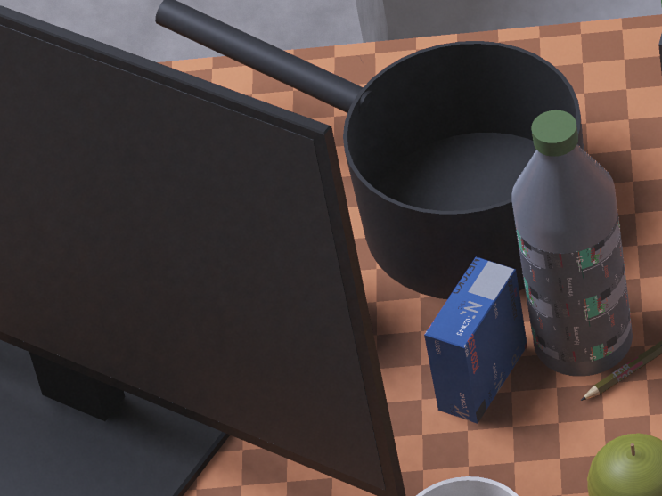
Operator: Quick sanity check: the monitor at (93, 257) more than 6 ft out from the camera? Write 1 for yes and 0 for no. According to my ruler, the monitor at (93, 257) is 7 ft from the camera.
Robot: 1
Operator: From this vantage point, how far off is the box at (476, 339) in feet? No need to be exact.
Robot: 7 ft
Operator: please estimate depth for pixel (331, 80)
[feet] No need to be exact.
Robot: 8 ft
